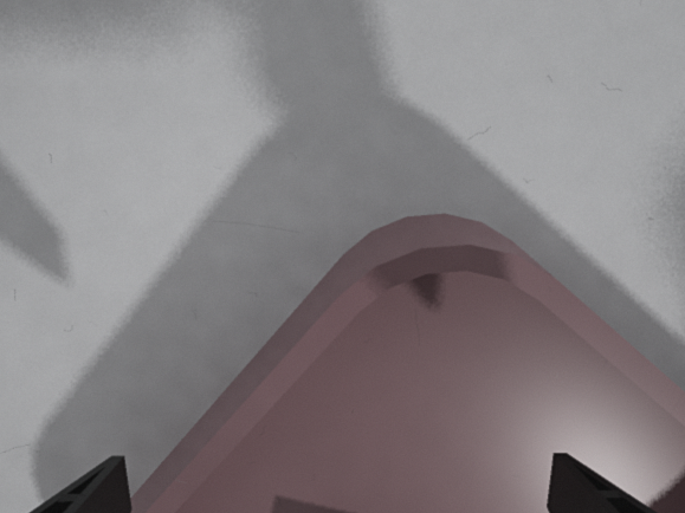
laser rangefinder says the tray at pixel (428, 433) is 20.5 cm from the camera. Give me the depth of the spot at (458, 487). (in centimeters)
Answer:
21.1
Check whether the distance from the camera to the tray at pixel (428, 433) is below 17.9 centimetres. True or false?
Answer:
False.
